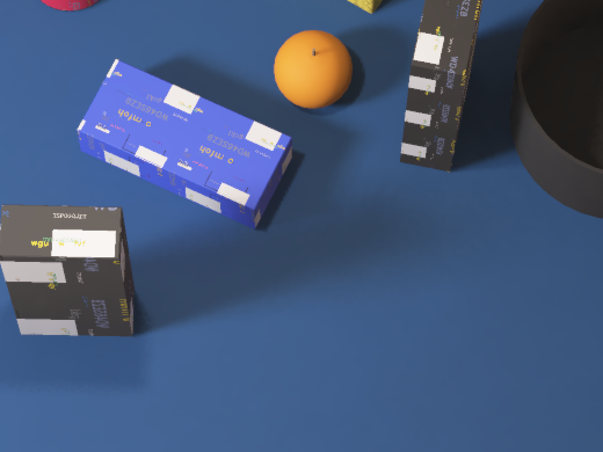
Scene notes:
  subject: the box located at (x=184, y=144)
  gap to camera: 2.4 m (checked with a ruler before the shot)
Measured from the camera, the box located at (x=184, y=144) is 2.4 m away.
